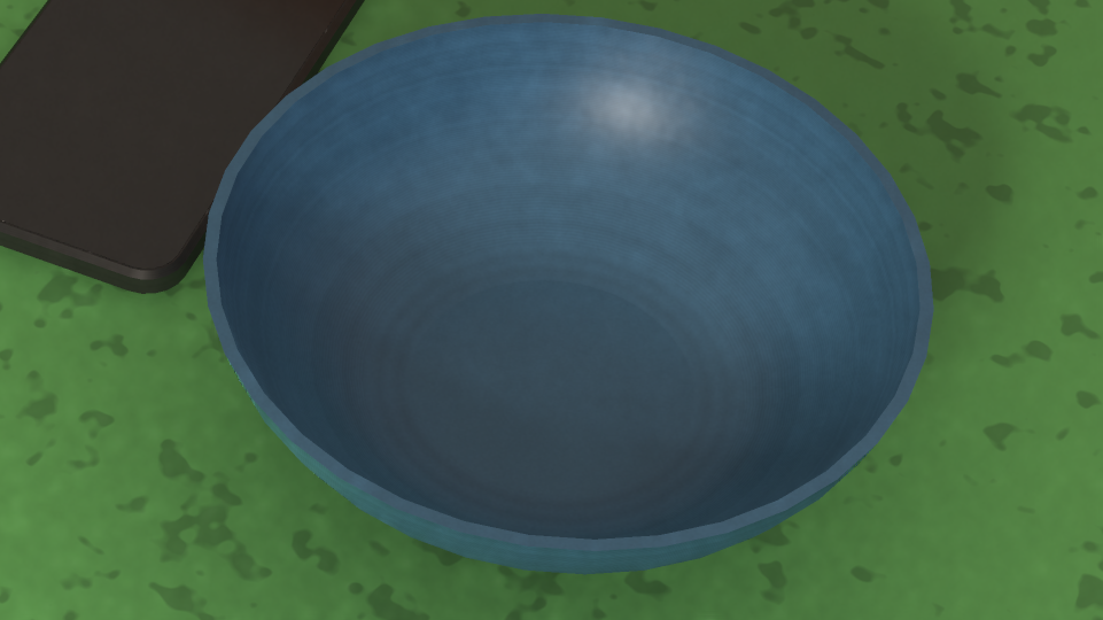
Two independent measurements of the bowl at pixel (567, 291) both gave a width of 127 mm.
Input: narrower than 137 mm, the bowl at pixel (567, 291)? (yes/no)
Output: Yes
